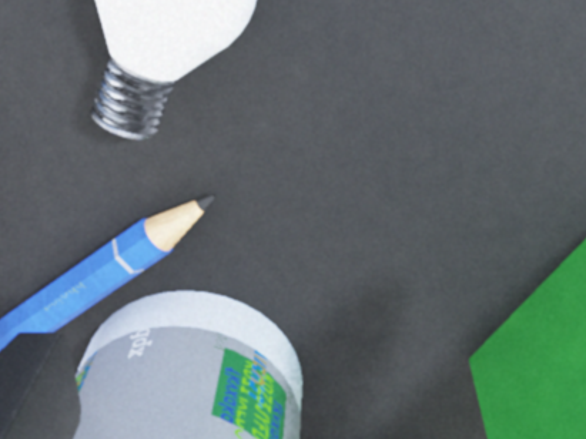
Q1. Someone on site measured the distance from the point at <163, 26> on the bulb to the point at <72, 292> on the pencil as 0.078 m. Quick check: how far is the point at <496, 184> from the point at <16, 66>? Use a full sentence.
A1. Going straight from the point at <496, 184> to the point at <16, 66> covers 0.111 m.

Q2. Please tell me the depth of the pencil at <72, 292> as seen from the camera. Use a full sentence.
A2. The scene depth at the pencil at <72, 292> is 0.195 m.

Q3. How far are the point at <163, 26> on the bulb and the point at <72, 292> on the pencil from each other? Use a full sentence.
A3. Measured point to point, the point at <163, 26> on the bulb and the point at <72, 292> on the pencil are 0.078 m apart.

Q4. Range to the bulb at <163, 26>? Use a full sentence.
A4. The depth of the bulb at <163, 26> is 0.144 m.

